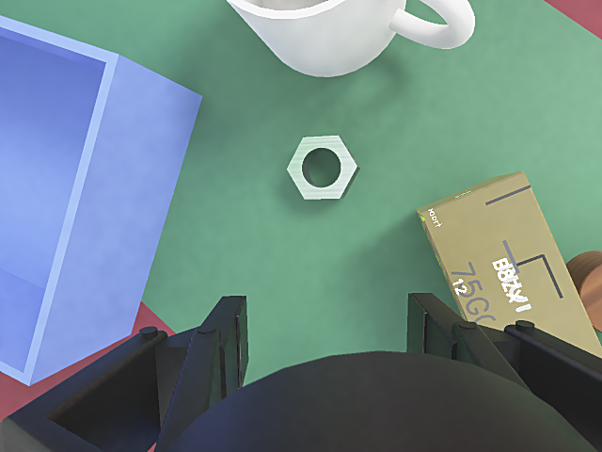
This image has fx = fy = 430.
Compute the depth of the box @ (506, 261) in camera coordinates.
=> approx. 17 cm
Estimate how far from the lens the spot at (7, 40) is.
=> approx. 27.9 cm
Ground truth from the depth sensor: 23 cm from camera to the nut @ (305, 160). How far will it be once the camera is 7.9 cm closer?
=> 15.1 cm
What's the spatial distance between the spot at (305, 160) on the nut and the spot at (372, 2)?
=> approx. 8.4 cm
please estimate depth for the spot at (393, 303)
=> approx. 23.8 cm
